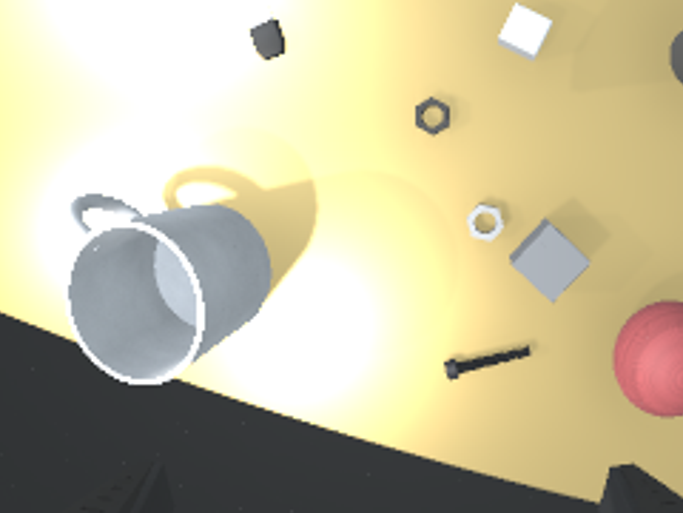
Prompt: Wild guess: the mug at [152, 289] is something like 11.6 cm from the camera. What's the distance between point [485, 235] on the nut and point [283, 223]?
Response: 12.5 cm.

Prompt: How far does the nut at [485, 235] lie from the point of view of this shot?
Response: 34.2 cm.

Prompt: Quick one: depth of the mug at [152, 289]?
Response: 39.6 cm.

